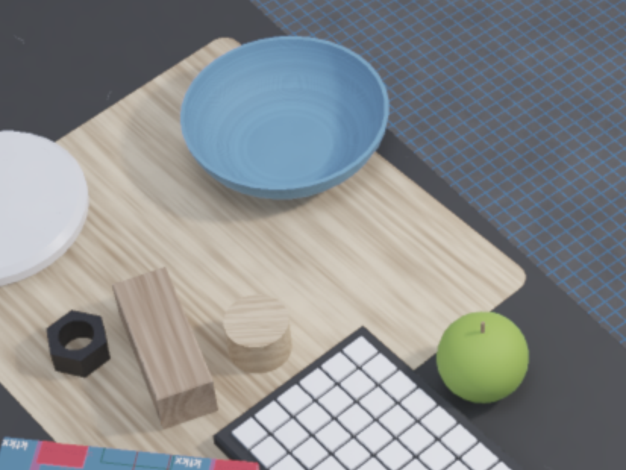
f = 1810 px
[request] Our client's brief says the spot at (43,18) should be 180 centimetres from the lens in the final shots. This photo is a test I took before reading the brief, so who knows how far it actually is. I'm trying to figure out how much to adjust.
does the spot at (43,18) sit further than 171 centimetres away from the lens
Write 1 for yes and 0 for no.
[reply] 0
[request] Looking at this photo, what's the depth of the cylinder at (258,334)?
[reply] 120 centimetres
